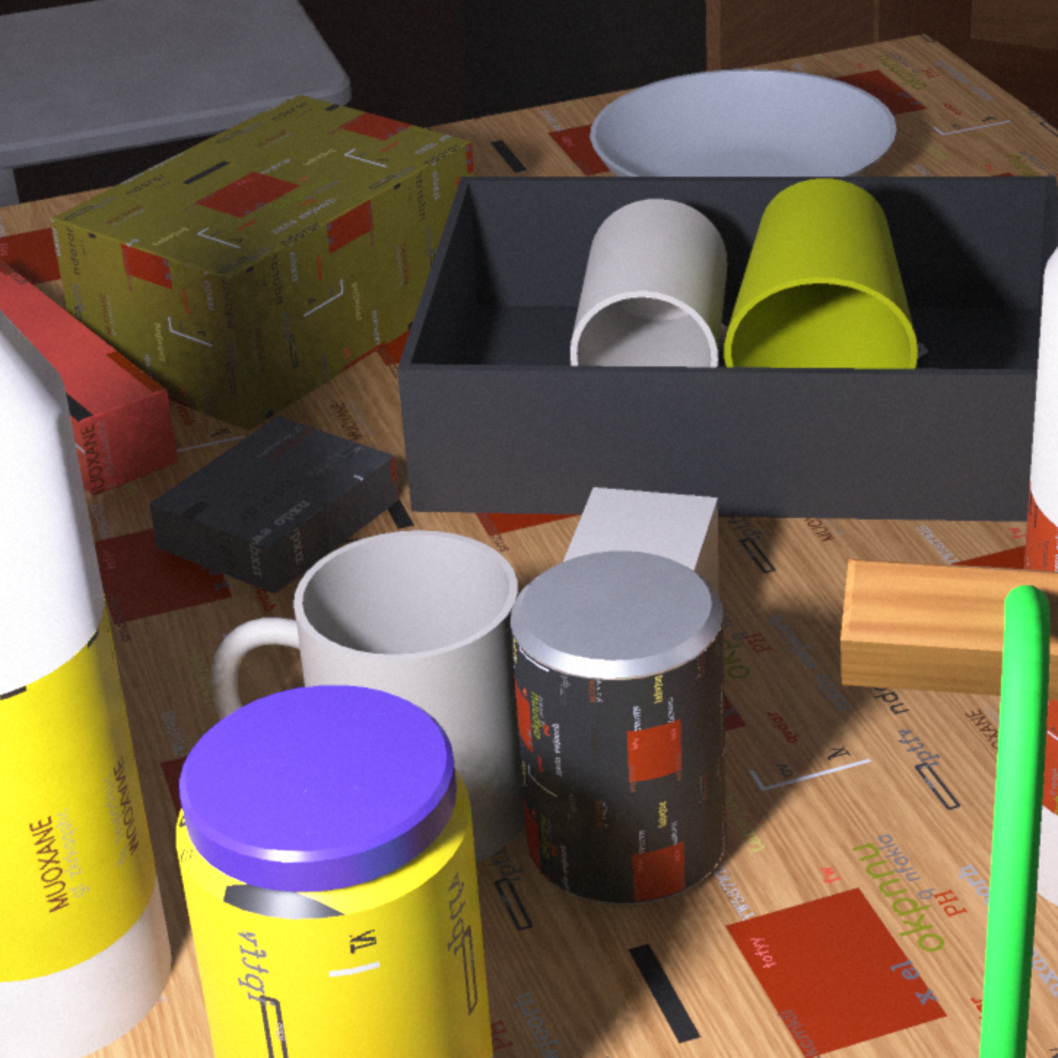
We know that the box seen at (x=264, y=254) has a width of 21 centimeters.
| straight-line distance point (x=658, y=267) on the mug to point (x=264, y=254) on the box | 19.1 centimeters. |
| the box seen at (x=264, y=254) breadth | 21 centimeters. |
